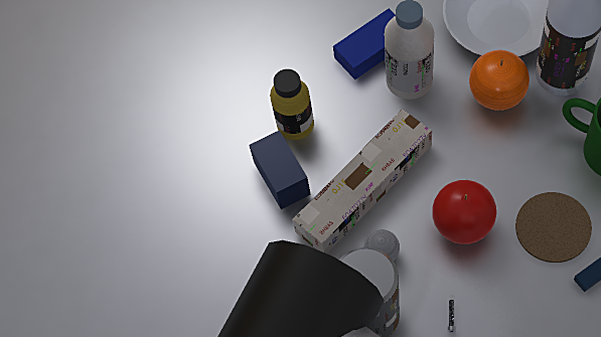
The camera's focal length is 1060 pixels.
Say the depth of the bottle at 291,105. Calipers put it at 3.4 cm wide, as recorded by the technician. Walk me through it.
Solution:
Real span = 3.4 cm, as given
Endpoints: (273, 108), (310, 100)
Span in pixels = √((310 − 273)² + (108 − 100)²) = 38 px
Depth = focal length × real span / span in pixels = 1060 × 3.4 / 38 = 94.8 cm
